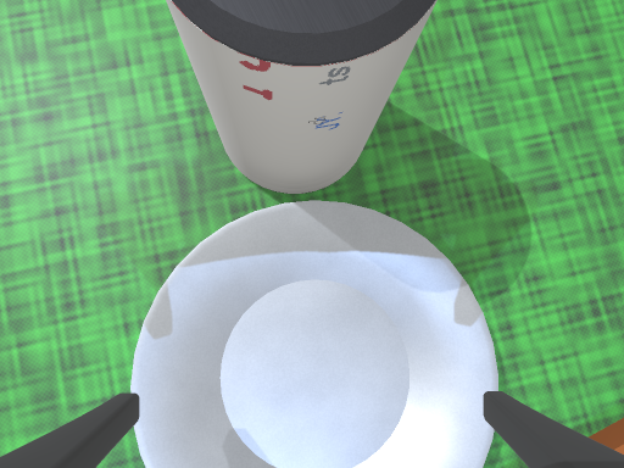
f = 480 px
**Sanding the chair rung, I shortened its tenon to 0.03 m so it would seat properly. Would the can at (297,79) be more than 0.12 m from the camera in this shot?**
no

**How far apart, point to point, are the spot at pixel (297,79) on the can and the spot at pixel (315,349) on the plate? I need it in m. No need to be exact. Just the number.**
0.13

